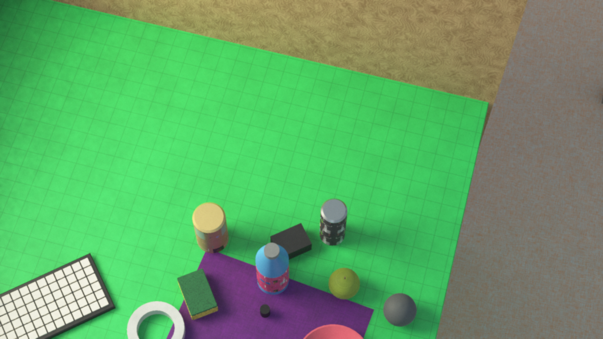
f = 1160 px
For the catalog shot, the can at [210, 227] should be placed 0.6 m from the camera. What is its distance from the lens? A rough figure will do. 2.3 m
